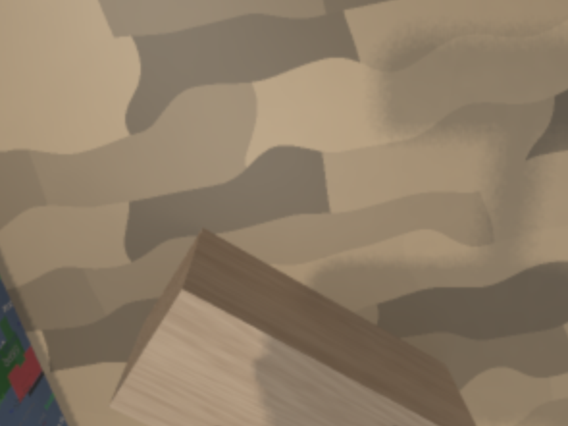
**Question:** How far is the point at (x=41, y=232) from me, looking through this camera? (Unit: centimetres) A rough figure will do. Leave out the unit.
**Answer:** 23

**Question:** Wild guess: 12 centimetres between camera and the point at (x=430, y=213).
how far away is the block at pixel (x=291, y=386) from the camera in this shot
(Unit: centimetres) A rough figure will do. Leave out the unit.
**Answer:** 19

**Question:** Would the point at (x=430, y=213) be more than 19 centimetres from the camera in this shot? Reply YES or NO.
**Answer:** YES

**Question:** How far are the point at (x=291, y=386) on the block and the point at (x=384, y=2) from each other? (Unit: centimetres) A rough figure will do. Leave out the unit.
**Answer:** 14

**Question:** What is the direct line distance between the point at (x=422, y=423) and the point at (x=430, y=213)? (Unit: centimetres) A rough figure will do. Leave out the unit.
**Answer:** 9

